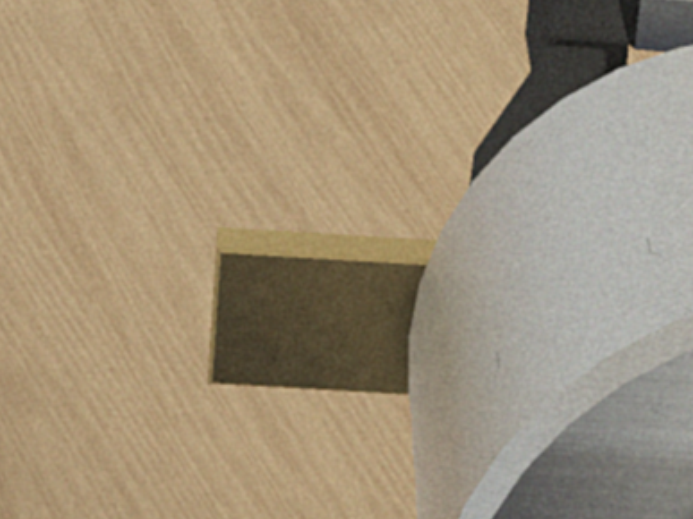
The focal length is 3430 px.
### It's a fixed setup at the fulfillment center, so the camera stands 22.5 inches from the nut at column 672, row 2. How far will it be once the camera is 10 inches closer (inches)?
12.5 inches

